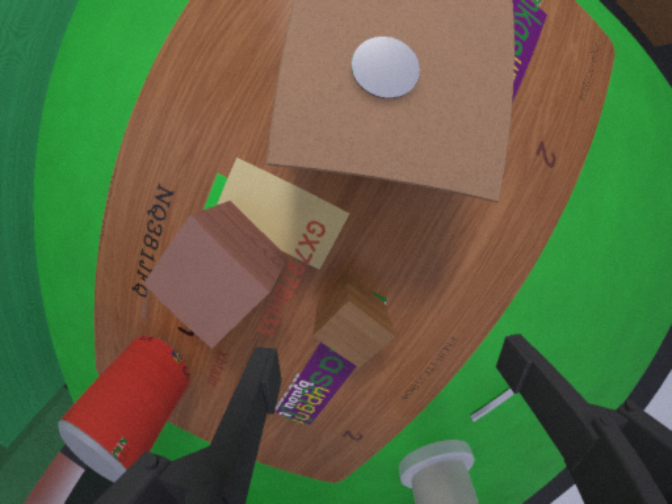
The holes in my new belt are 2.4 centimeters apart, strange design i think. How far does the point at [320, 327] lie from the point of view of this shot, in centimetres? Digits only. 15.5
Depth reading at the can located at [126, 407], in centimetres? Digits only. 13.4
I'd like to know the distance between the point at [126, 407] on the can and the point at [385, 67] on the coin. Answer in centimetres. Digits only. 23.8
